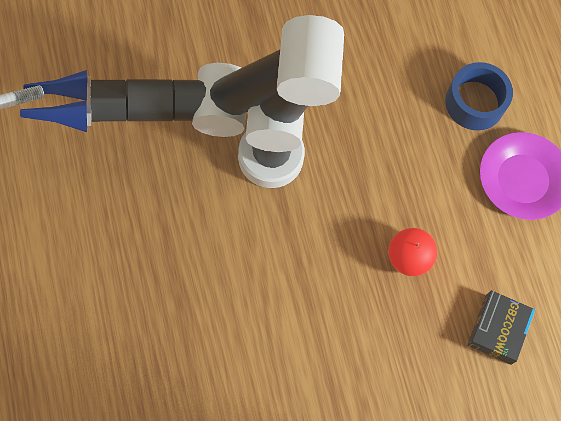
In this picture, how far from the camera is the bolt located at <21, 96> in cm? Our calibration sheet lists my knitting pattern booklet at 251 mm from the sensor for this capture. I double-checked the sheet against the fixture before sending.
Around 132.2 cm.
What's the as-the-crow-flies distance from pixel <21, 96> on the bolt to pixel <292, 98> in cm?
Around 42.1 cm.
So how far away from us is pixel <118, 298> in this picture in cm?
Around 136.7 cm.
